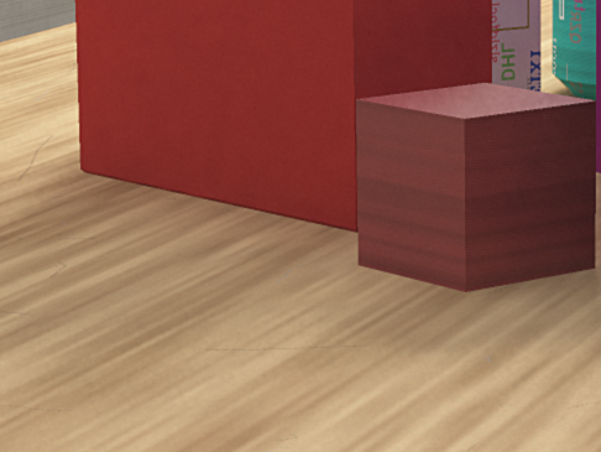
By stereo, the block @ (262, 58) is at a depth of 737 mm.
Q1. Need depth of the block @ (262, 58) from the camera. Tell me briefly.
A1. The depth is 737 mm.

